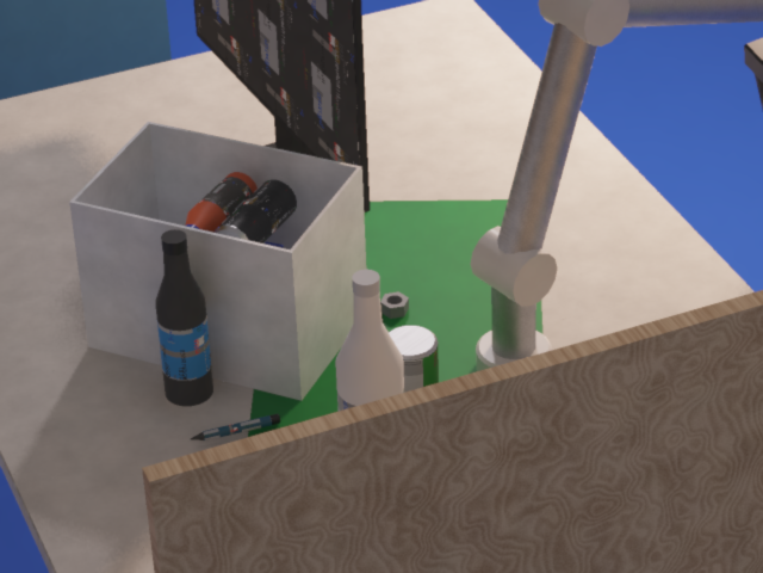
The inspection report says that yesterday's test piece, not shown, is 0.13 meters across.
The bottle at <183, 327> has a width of 0.06 meters.
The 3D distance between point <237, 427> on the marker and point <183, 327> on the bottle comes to 0.14 meters.
